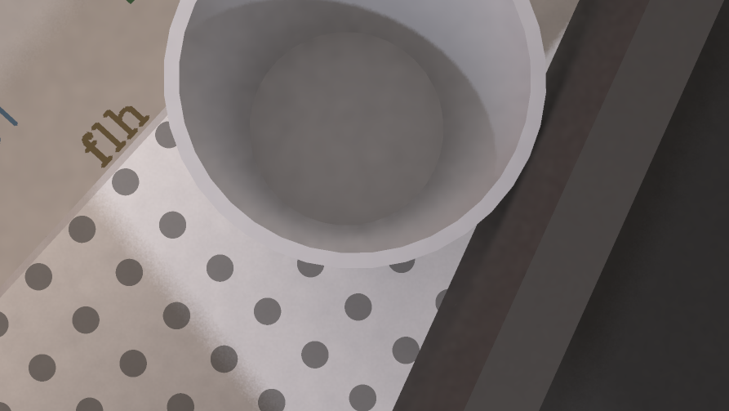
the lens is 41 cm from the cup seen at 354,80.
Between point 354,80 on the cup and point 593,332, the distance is 6.2 cm.
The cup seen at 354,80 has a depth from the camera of 41 cm.
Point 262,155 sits 40.9 cm from the camera.
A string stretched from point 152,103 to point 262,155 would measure 48.4 cm.
